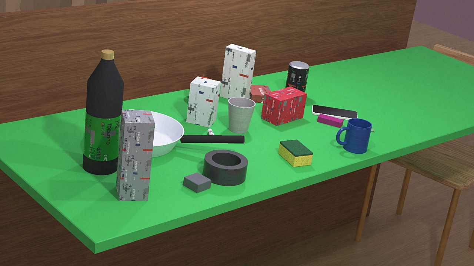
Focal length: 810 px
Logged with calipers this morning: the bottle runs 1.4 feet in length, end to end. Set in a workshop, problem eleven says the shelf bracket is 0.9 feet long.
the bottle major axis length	1.4 feet
